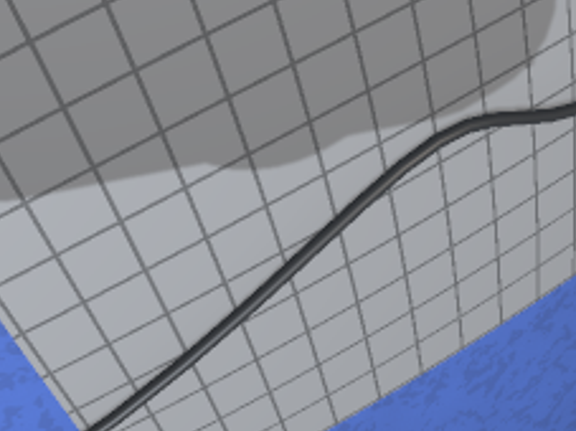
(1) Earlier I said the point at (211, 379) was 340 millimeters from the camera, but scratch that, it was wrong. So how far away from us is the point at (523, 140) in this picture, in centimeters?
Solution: 25.7 cm.
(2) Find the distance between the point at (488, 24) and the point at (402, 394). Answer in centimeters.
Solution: 14.1 cm.
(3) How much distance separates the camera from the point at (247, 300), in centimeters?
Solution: 23.4 cm.
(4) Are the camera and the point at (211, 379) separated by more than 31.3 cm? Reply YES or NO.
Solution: NO.
